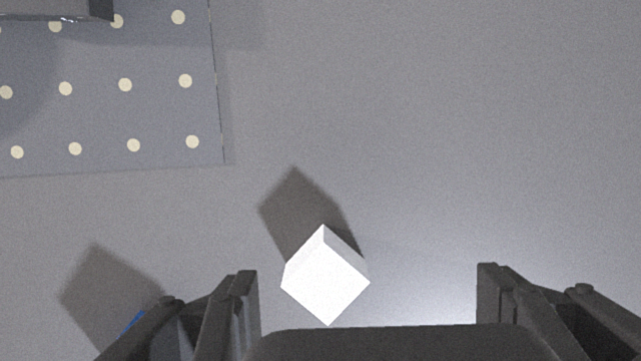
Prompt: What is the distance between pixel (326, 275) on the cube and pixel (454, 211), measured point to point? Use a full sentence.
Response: Between pixel (326, 275) on the cube and pixel (454, 211), the distance is 0.084 metres.

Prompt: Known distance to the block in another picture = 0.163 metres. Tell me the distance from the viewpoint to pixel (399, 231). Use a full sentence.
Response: The scene depth at pixel (399, 231) is 0.28 metres.

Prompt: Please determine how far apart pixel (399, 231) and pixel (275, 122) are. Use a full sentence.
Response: The Euclidean distance from pixel (399, 231) to pixel (275, 122) measures 0.093 metres.

